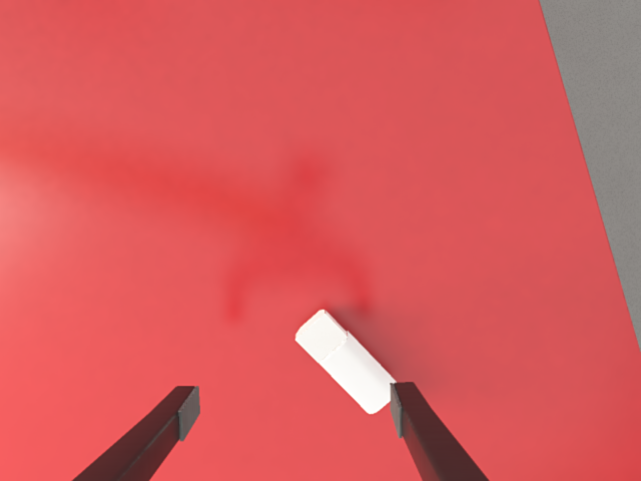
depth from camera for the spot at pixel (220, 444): approximately 23.4 cm
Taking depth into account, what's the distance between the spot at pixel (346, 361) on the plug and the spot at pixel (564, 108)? approximately 17.1 cm
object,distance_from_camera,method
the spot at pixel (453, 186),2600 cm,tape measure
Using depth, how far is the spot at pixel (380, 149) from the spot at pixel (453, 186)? approximately 4.3 cm
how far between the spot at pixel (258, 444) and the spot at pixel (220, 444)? approximately 2.1 cm
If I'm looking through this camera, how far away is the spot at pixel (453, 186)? 2600 cm can't be right. It looks like about 21.5 cm.
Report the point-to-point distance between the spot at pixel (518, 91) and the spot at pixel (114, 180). approximately 21 cm
